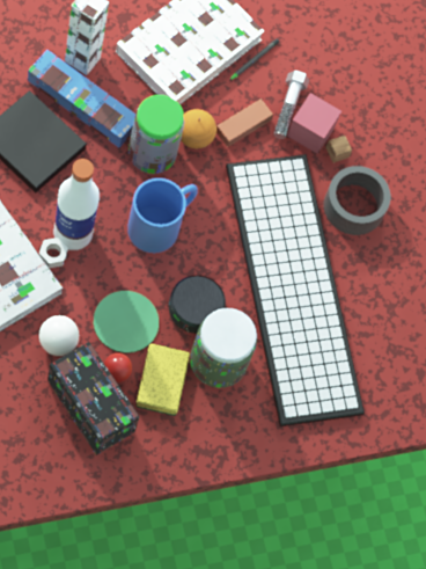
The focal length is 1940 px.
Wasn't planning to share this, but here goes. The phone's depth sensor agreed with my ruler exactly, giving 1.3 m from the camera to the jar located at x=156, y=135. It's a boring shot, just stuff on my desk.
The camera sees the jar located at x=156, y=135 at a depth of 1.3 m.
